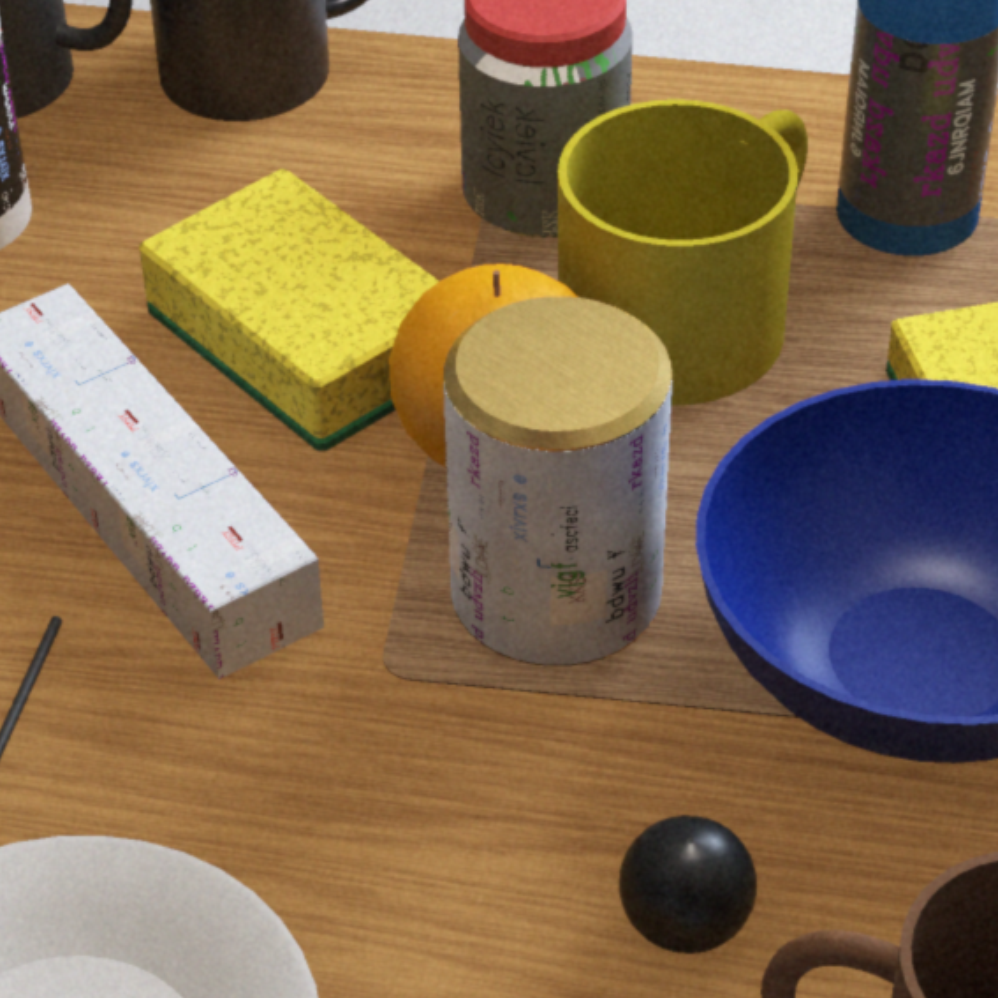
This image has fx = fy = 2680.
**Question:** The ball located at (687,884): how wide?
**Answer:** Around 4.1 centimetres.

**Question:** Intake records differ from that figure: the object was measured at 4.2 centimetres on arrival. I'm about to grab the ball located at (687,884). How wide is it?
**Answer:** 4.2 centimetres.

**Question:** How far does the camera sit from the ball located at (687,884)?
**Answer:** Around 82.7 centimetres.

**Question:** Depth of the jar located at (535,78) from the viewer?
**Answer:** Around 104.6 centimetres.

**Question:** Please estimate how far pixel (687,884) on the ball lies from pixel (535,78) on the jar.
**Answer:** Around 36.7 centimetres.

